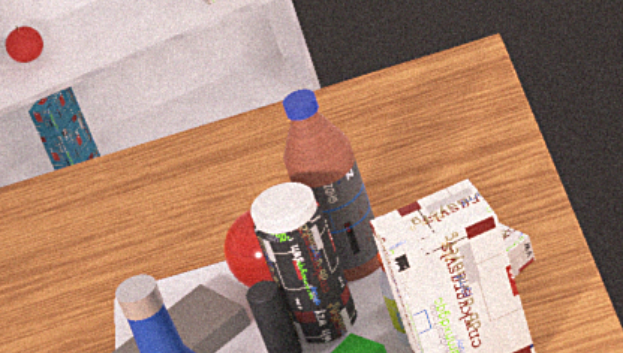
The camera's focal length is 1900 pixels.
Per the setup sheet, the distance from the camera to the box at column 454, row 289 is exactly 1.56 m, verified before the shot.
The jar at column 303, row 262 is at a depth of 1.67 m.
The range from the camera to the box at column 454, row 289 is 1.56 m.
